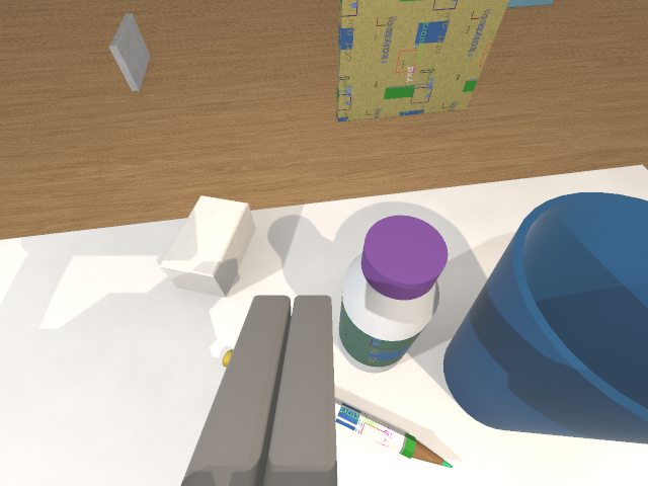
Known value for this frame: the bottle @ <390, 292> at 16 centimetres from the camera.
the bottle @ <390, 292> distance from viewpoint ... 16 centimetres
